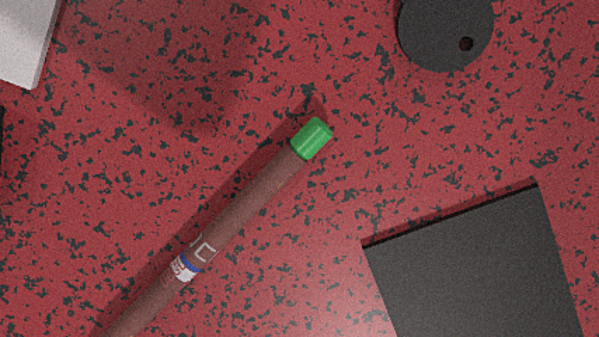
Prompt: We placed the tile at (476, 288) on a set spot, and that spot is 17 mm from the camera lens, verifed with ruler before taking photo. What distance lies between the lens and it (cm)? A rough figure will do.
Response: Roughly 17 cm. The 17 mm figure must have the wrong number or unit.

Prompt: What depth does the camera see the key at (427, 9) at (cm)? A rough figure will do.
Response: Around 15 cm

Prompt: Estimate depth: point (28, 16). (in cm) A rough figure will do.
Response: Around 14 cm

